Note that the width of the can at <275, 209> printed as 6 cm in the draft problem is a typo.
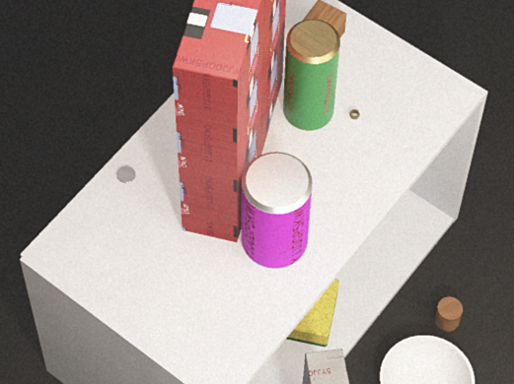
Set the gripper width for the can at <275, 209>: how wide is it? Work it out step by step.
Distance from the camera ≈ 150.1 cm
Edges: (242, 209), (310, 210)
Apparent size = √((310 - 242)² + (210 - 209)²) = 68 px
Focal length ≈ 1610 px
True size = distance from the camera × apparent size / focal length = 150.1 × 68 / 1610 = 6.3 cm
